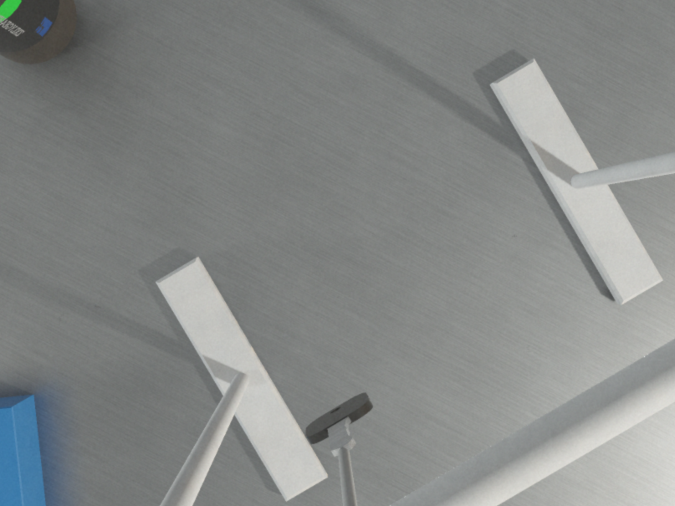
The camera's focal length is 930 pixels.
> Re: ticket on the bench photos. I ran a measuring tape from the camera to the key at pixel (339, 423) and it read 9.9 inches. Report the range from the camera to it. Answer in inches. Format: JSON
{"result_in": 9.9}
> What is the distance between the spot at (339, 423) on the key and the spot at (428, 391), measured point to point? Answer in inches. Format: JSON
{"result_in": 11.3}
